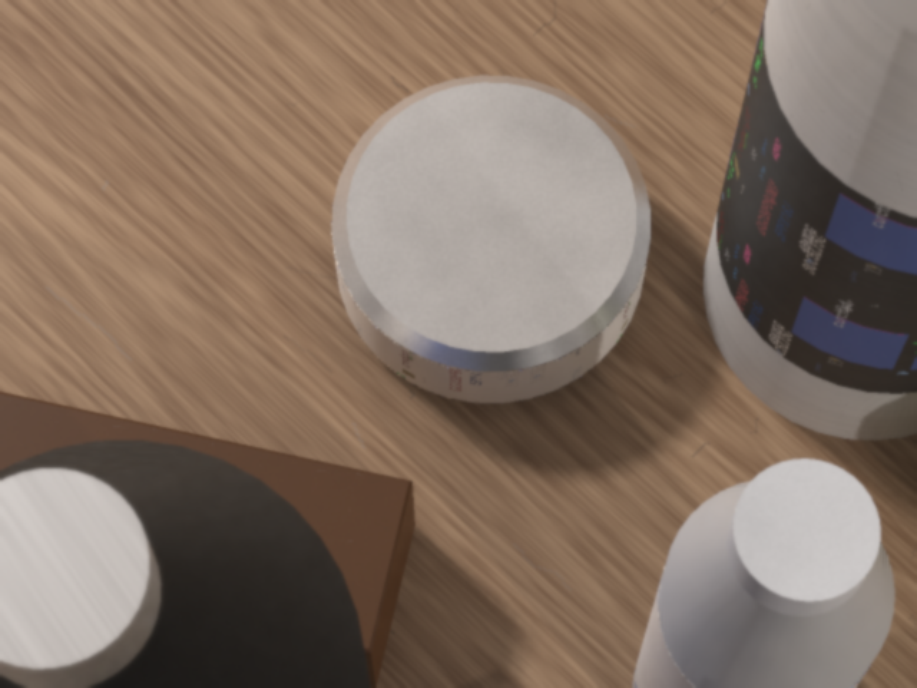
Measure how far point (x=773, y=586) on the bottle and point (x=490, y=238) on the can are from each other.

0.189 meters.

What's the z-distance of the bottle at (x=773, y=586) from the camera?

0.535 meters.

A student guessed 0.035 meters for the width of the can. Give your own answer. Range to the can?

0.699 meters.

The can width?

0.084 meters.

